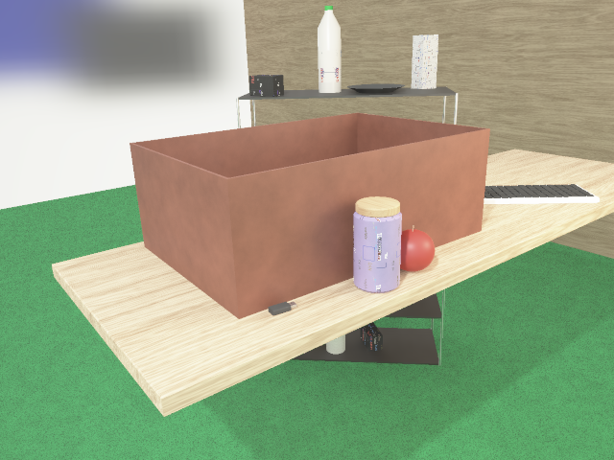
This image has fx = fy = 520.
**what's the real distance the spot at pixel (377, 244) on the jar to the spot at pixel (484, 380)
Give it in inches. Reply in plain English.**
~60 in

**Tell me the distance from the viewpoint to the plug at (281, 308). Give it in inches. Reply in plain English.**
It's about 32 in away.

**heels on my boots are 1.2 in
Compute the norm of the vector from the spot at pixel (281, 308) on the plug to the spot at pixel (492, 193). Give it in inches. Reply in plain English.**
About 30 in apart.

